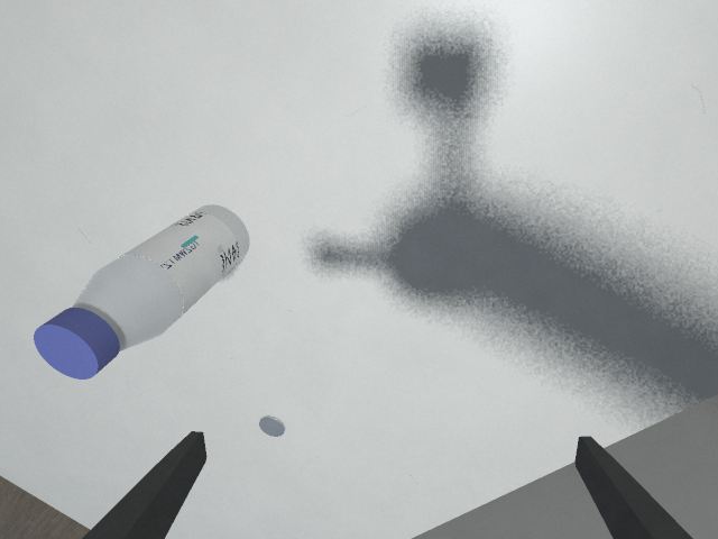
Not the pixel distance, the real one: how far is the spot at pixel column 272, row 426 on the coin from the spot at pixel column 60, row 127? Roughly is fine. about 11 inches
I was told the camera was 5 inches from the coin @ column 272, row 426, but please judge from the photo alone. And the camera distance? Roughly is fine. about 15 inches
